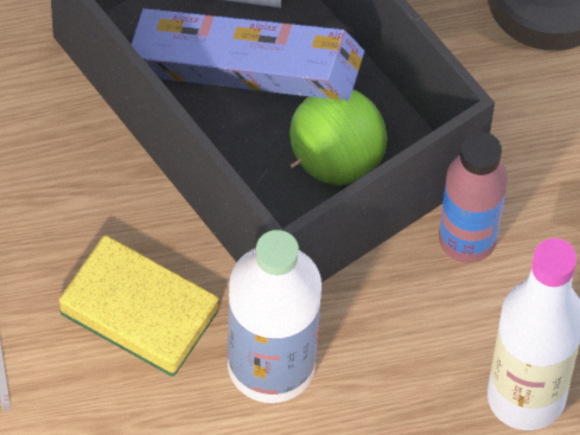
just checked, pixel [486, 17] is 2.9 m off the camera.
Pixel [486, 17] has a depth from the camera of 2.9 m.
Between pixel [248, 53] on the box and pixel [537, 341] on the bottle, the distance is 0.3 m.
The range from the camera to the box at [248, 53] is 2.8 m.
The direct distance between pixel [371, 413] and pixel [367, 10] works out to 0.3 m.
